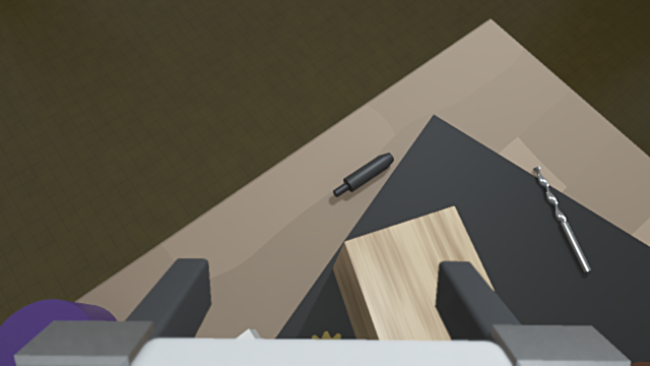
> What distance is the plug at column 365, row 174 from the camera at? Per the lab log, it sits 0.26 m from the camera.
0.26 m.
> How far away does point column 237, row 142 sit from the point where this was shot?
1.28 m.
